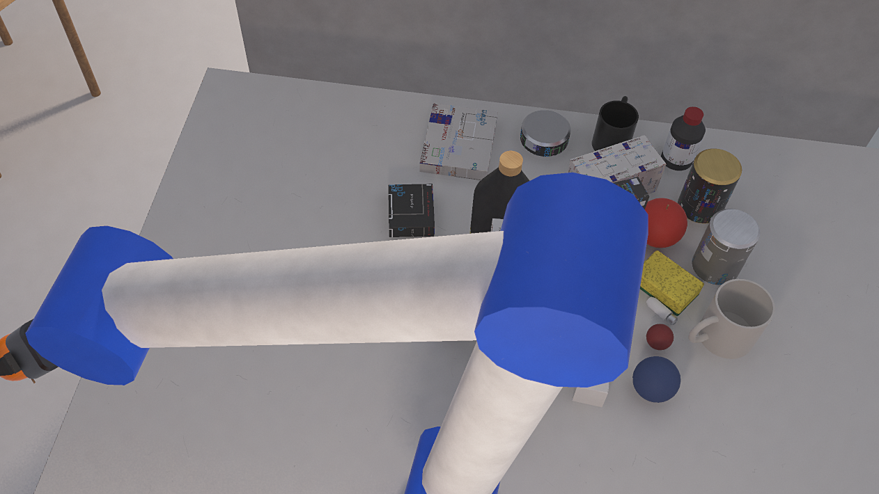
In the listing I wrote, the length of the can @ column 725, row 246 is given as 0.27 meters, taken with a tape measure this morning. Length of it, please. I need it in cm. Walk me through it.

True size ≈ 27.0 cm (from the question)
No estimate is needed, so the answer is 27.0 cm.
